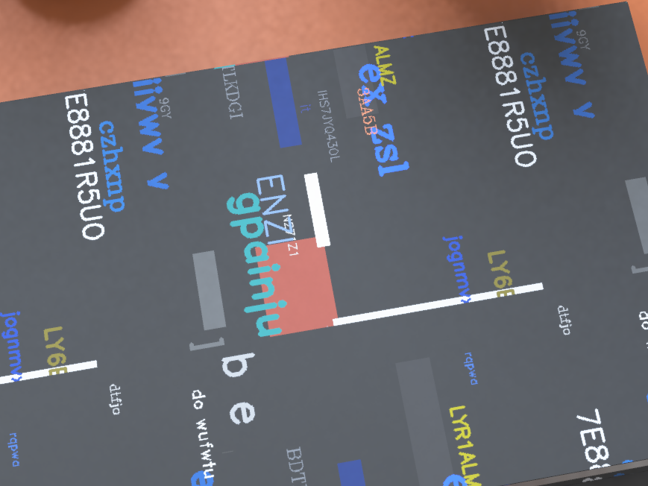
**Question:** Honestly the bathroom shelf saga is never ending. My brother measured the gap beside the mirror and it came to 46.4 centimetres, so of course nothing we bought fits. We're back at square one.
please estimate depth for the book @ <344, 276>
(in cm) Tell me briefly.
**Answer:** 51.7 cm, roughly.

